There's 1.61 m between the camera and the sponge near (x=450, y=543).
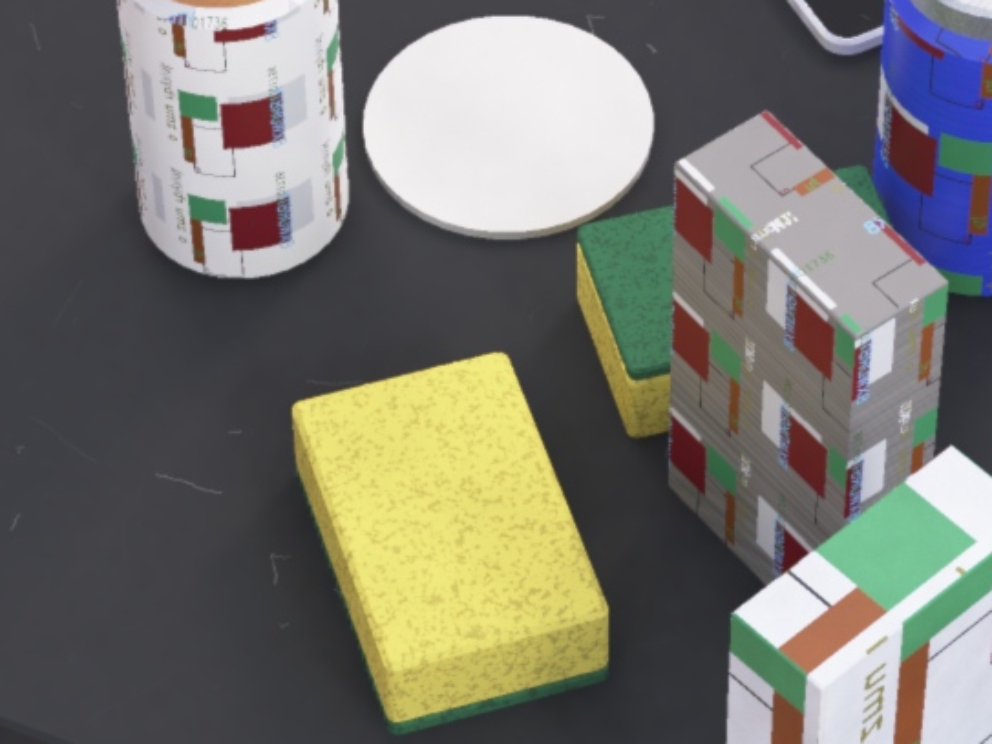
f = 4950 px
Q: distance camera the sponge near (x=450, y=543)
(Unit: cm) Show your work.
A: Depth = 161.0 cm (your figure)
There's nothing to calculate: the depth is 161.0 cm.
